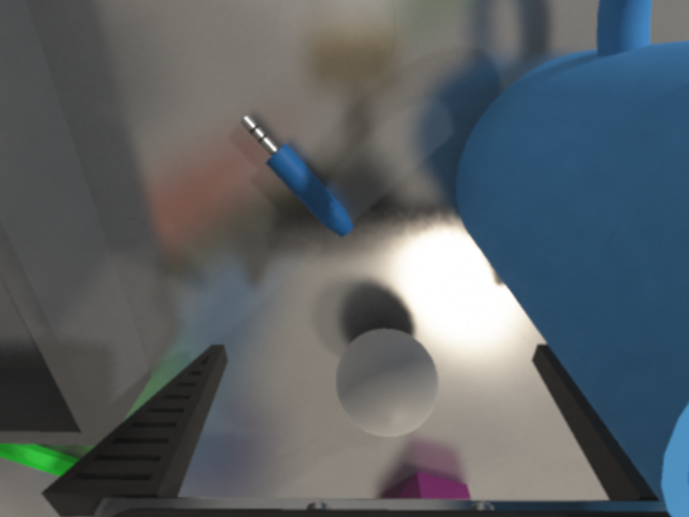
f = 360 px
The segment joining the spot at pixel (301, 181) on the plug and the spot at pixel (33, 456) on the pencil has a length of 21 cm.
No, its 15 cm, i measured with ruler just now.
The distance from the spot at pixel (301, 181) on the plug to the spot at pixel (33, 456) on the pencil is 15 cm.
